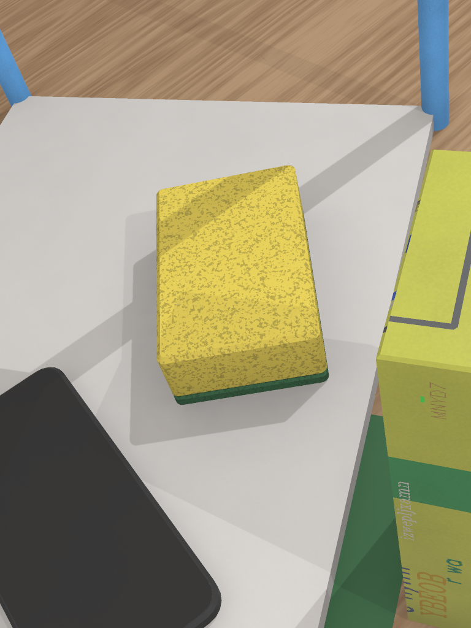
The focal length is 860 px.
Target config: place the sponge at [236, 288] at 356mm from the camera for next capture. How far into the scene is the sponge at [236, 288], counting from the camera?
The depth at the sponge at [236, 288] is 361mm.

